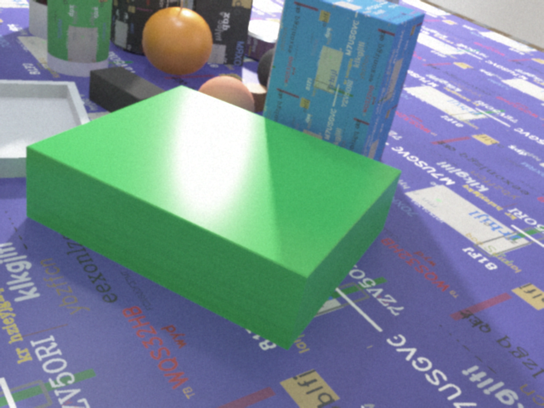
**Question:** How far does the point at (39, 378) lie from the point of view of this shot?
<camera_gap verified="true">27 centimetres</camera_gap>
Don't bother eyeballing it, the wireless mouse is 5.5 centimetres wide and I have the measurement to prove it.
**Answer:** 27 centimetres

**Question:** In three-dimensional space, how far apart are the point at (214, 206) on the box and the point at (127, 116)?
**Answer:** 11 centimetres

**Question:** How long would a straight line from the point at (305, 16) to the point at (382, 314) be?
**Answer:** 19.3 centimetres

